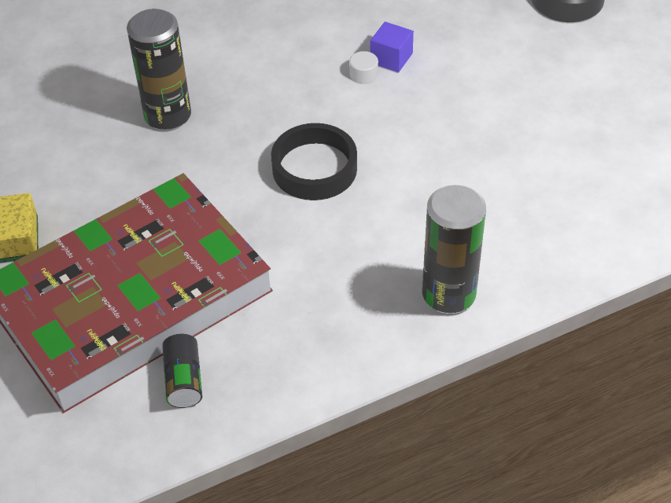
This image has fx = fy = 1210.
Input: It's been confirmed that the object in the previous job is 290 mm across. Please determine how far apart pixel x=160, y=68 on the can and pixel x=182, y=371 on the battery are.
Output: 348 mm.
